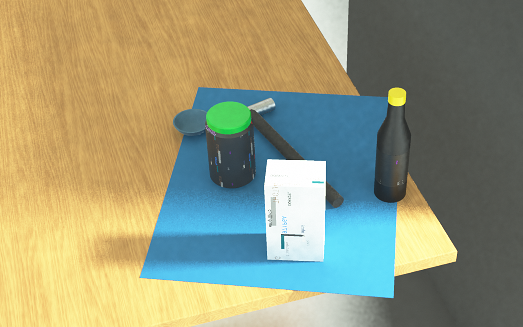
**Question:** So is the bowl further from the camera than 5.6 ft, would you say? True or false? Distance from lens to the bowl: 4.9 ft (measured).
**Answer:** False

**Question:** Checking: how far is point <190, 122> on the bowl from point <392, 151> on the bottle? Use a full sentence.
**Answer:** Point <190, 122> on the bowl and point <392, 151> on the bottle are 1.2 ft apart.

